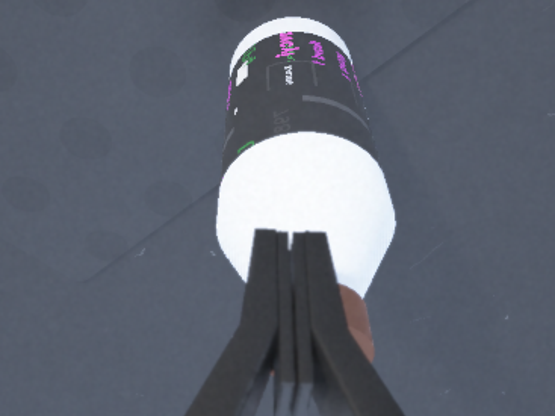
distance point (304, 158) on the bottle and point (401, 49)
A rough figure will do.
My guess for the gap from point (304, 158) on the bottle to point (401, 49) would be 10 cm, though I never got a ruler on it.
12 cm.

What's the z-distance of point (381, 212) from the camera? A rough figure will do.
17 cm.

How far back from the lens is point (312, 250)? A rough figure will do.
11 cm.

